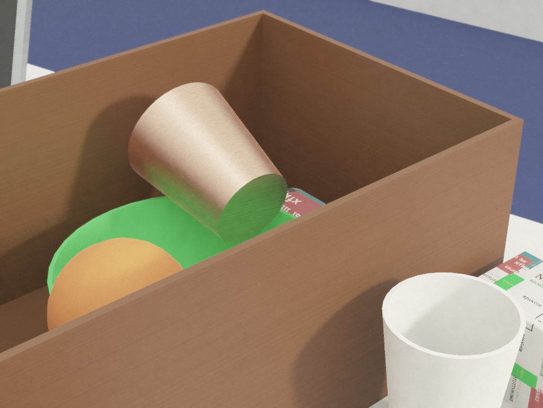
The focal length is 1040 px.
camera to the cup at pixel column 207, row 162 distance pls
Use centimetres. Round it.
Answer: Approx. 71cm
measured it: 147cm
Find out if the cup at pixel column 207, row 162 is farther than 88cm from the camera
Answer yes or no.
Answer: Yes
